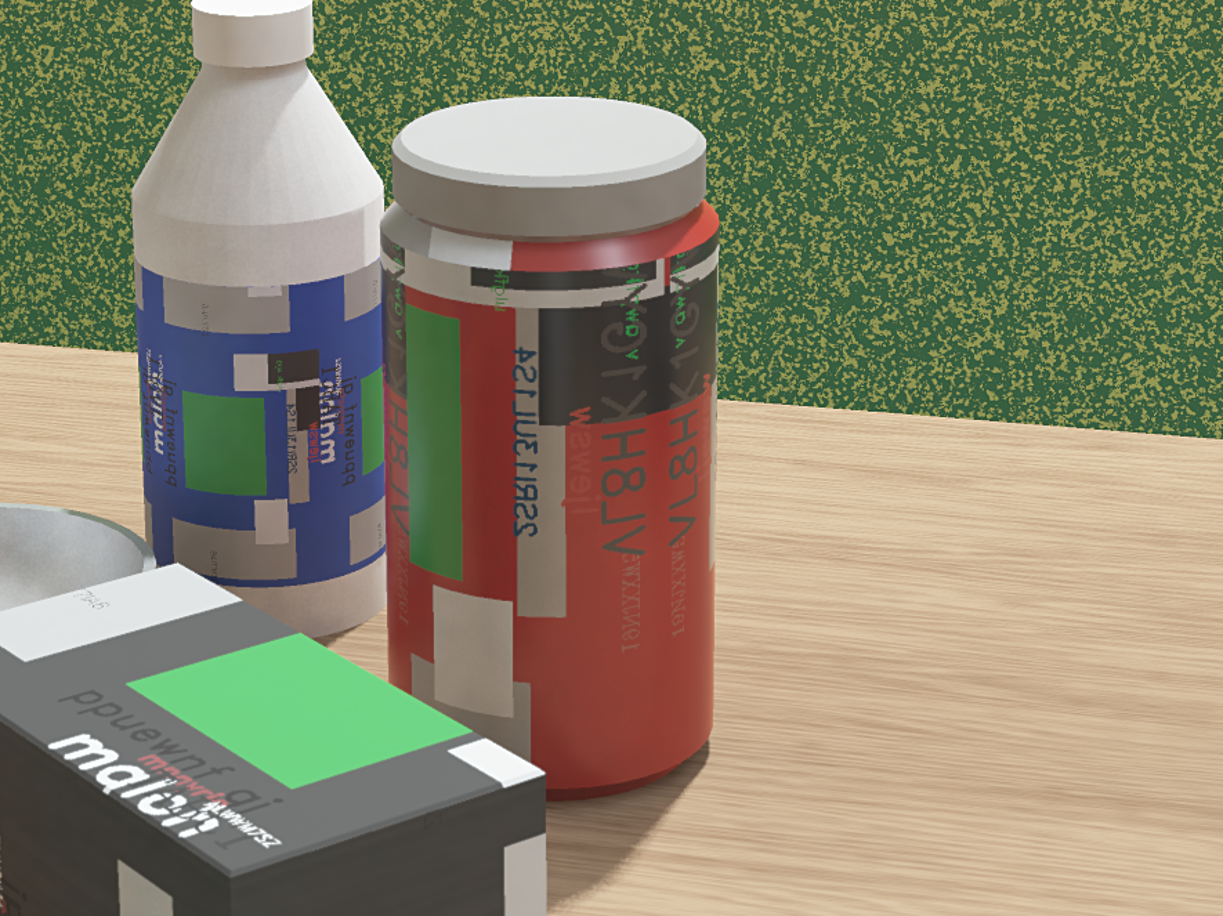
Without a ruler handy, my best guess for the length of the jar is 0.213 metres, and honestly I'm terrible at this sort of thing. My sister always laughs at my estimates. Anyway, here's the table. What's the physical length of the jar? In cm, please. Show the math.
Distance ≈ 82.9 cm
Endpoints: (549, 97), (549, 800)
Apparent span = 800 - 97 = 703 px
Focal length ≈ 3630 px
Actual span = distance · apparent span / focal length = 82.9 · 703 / 3630 = 16.1 cm
